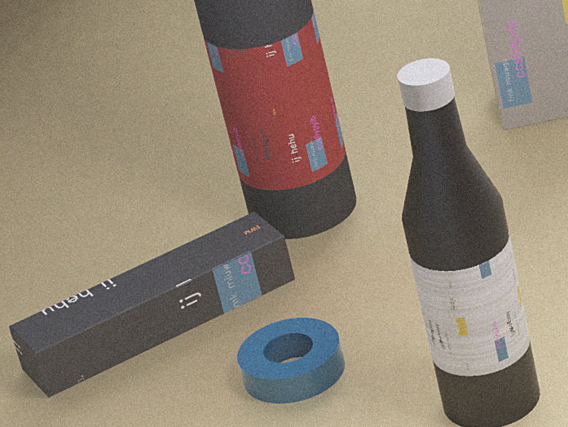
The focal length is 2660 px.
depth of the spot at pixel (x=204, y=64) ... 2.1m
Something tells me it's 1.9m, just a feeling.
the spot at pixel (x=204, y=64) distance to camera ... 2.1m
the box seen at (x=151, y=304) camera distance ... 1.7m
